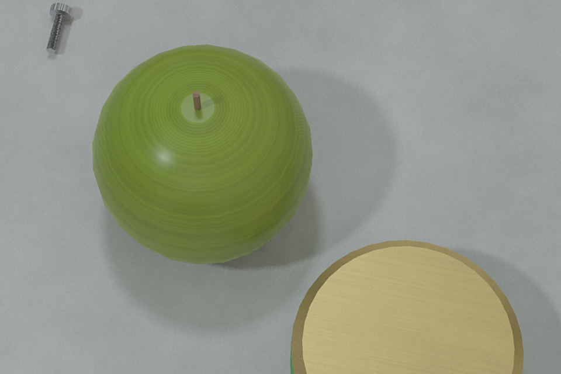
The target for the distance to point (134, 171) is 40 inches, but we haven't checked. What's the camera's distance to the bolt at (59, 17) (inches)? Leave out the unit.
23.2
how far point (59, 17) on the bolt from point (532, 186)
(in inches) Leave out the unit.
8.3
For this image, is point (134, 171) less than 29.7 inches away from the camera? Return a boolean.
true
